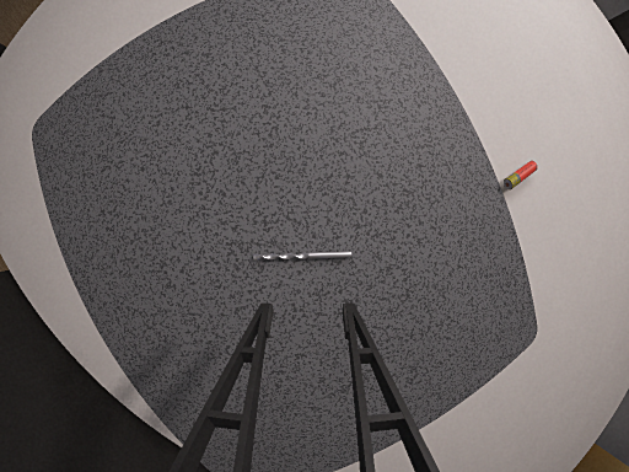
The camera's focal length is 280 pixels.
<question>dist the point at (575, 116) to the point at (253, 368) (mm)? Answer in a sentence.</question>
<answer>The 3D distance between the point at (575, 116) and the point at (253, 368) comes to 401 millimetres.</answer>
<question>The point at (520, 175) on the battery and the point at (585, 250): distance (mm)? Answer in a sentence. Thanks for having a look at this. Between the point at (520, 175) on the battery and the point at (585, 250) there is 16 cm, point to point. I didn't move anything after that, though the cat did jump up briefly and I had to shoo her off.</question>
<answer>The straight-line distance between the point at (520, 175) on the battery and the point at (585, 250) is 160 millimetres.</answer>
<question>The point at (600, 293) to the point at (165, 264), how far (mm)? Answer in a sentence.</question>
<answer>The segment joining the point at (600, 293) and the point at (165, 264) has a length of 490 millimetres.</answer>
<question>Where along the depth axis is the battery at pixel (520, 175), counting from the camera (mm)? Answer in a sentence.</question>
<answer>Seen from the camera, the battery at pixel (520, 175) lies at a depth of 187 millimetres.</answer>
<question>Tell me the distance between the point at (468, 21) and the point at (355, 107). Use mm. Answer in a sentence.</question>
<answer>Taking depth into account, the point at (468, 21) and the point at (355, 107) are 174 millimetres apart.</answer>
